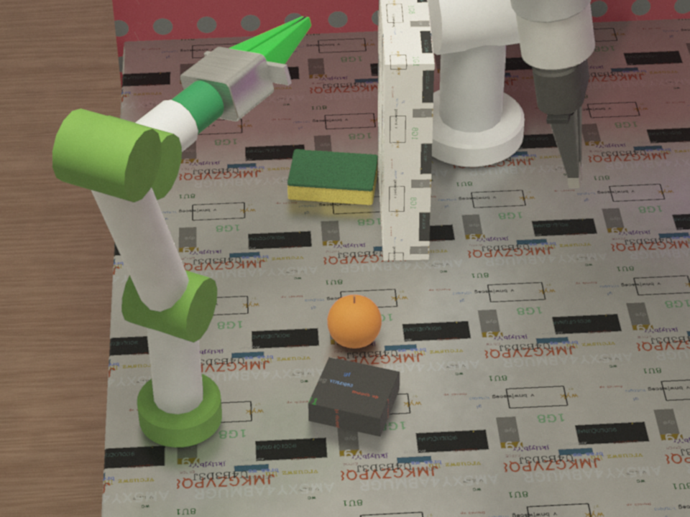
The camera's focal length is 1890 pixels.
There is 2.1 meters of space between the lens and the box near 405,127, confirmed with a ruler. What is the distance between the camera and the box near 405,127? 2.1 meters.
